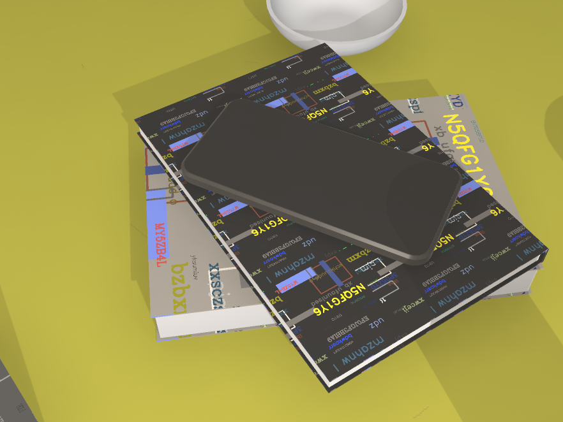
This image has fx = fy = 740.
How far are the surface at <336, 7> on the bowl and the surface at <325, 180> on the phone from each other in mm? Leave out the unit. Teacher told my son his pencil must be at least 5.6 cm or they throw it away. 227
